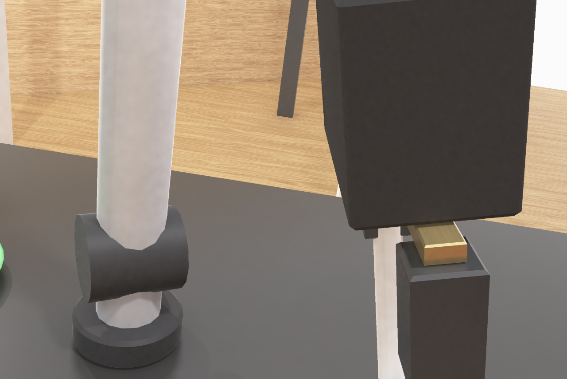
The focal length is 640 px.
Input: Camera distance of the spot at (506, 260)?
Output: 38.1 inches.
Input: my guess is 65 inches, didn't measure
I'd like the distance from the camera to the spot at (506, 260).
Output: 38.1 inches.
